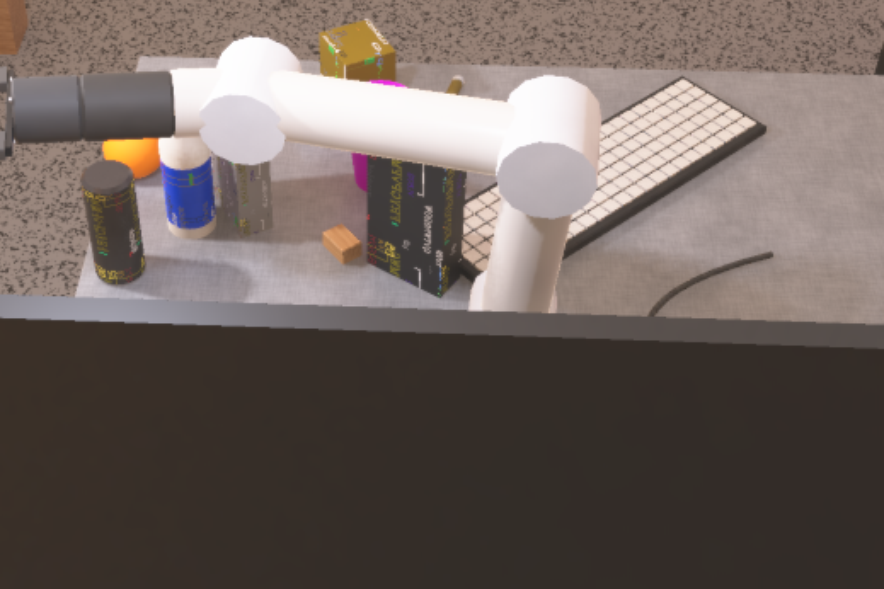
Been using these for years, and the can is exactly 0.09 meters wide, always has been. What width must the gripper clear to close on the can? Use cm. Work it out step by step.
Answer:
Physical size = 9.0 cm (from the question)
So the width is 9.0 cm.
